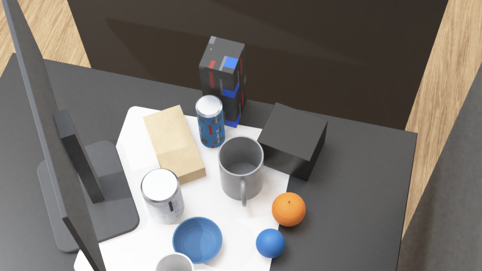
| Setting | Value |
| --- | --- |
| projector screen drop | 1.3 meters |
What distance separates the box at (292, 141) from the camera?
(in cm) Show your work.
Real span ~ 12.9 cm
Endpoints: (262, 130), (320, 152)
Span in pixels = sqrt((320 - 262)**2 + (152 - 130)**2) = 62 px
Focal length ~ 720 px
Depth = focal length * real span / span in pixels = 720 * 12.9 / 62 = 149.8 cm
